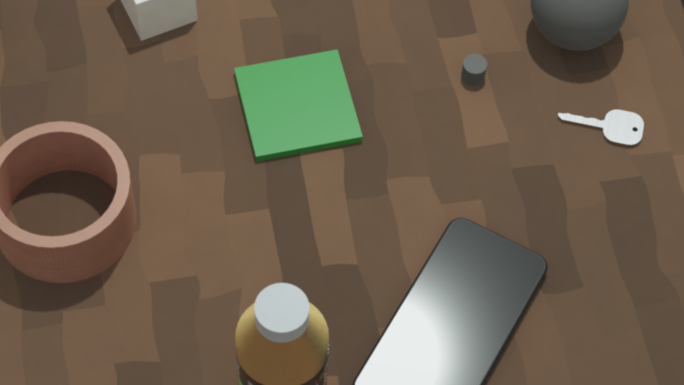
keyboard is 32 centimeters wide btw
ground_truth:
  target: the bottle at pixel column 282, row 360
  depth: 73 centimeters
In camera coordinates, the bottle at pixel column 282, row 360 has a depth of 73 centimeters.
